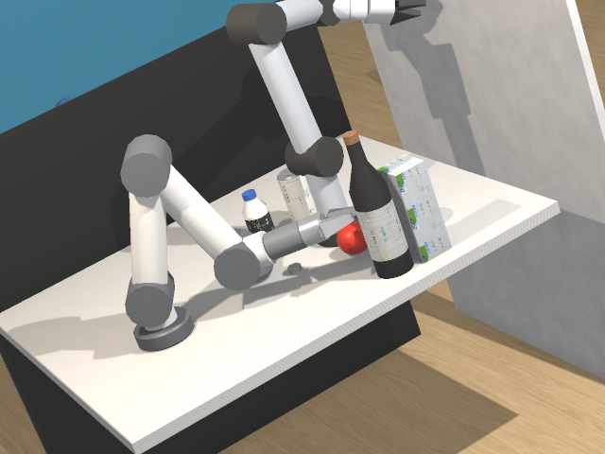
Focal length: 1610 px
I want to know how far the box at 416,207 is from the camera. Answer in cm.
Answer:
314 cm
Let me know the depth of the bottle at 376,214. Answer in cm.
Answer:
311 cm
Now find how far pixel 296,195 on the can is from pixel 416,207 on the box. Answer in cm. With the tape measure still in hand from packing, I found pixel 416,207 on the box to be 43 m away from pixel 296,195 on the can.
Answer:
That 43 m doesn't fit this picture. I'd estimate 43 cm.
